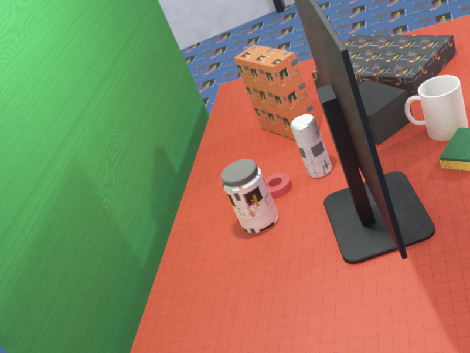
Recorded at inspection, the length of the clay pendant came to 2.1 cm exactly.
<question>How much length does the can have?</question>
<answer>My estimate is 14 cm.</answer>
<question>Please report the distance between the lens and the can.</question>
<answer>It's about 135.1 cm away.</answer>
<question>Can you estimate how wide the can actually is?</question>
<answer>5.2 cm or so.</answer>
